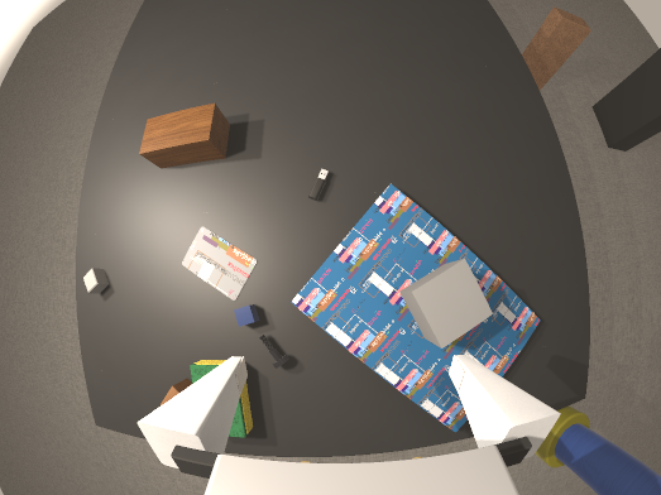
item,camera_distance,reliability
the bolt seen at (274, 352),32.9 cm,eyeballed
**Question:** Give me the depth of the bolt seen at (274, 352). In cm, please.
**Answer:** 29.2

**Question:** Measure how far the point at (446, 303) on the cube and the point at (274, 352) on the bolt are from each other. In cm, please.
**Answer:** 18.2

